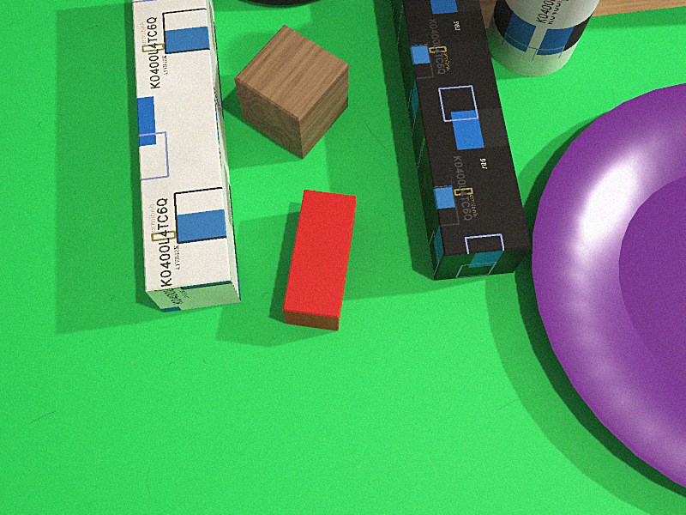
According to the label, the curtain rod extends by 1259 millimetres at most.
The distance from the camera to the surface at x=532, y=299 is 366 millimetres.
